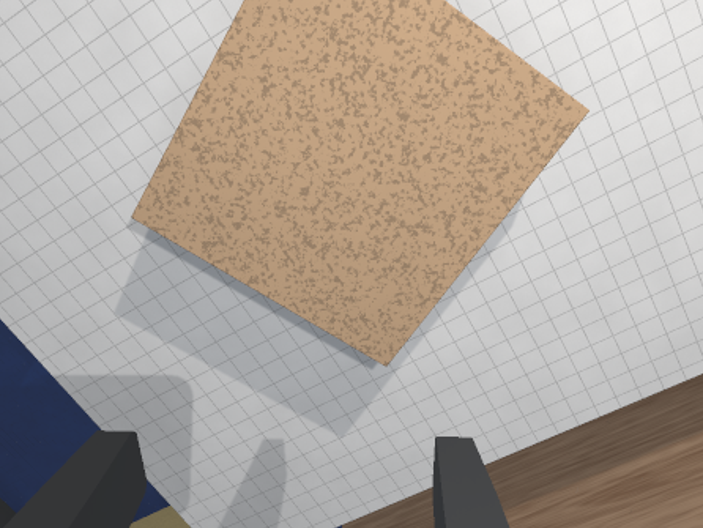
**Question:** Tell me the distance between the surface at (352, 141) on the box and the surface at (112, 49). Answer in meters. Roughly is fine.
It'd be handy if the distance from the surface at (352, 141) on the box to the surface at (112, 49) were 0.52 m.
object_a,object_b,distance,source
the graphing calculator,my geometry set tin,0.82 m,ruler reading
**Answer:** approximately 0.18 m

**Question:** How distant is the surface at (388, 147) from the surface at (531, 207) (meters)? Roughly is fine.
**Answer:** approximately 0.14 m

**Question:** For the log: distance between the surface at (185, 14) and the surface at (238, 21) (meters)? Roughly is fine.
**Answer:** approximately 0.08 m

